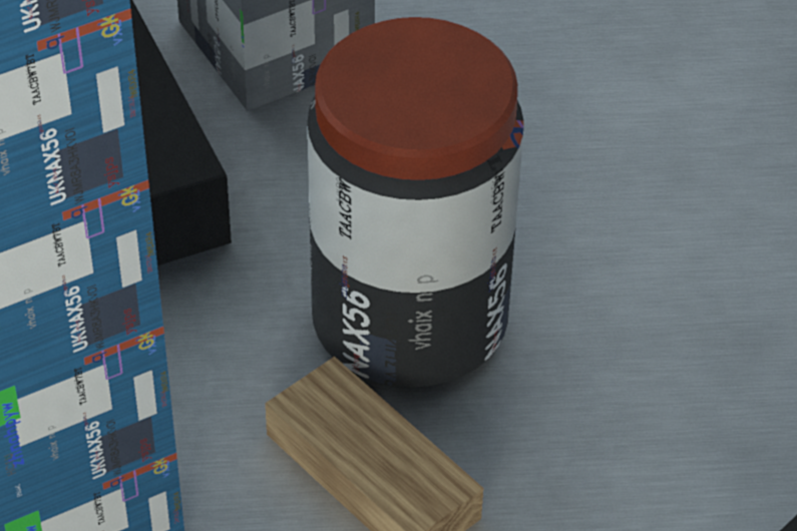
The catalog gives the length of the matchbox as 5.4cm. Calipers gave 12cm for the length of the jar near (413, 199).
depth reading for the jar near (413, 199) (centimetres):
65.1
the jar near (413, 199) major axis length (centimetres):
12
